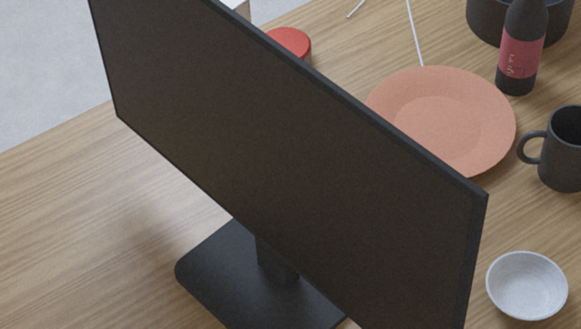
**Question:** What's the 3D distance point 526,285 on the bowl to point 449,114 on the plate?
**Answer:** 0.309 m

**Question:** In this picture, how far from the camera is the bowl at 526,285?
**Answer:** 1.329 m

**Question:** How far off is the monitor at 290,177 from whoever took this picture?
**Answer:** 1.098 m

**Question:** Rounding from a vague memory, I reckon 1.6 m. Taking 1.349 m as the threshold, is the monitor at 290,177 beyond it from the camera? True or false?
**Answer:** False

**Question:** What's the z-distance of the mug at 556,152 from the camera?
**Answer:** 1.376 m

